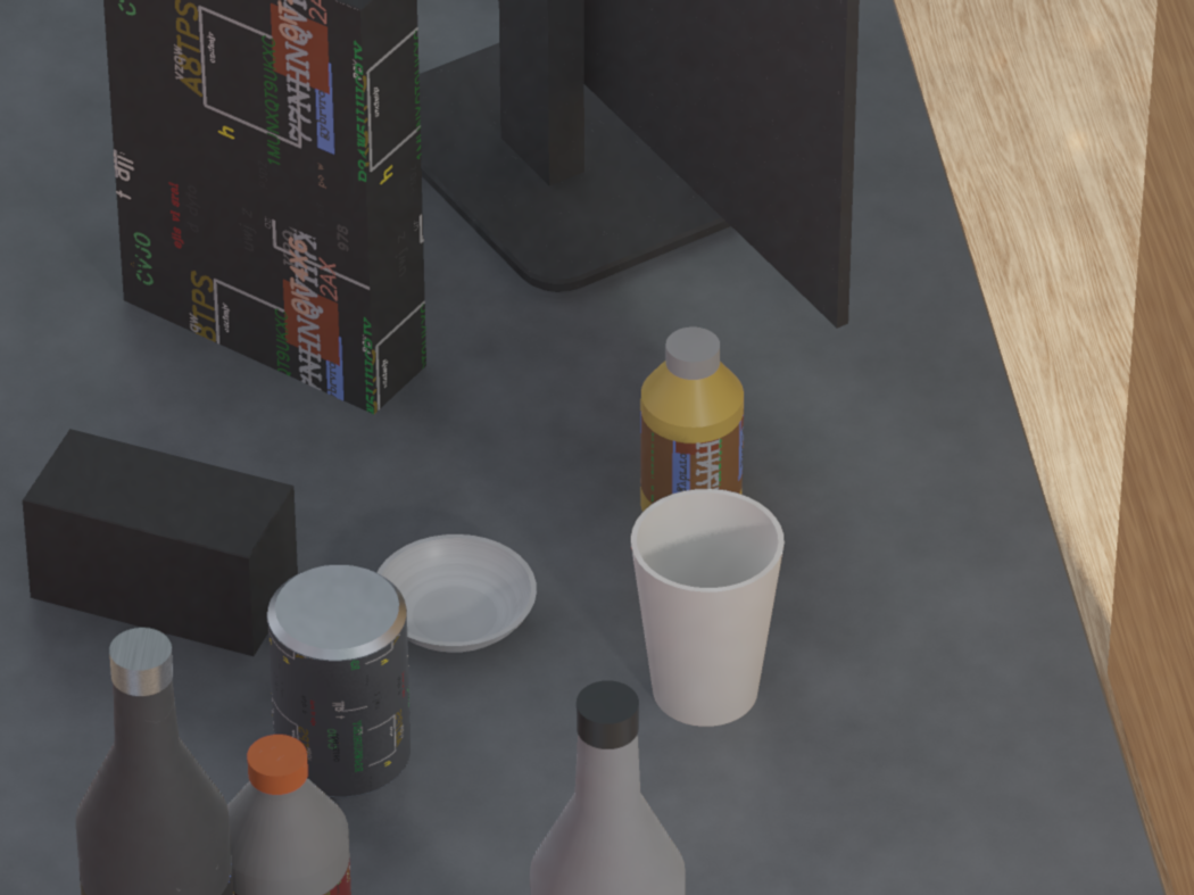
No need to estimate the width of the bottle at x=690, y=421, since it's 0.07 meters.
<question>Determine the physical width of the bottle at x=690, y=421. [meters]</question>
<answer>0.07</answer>
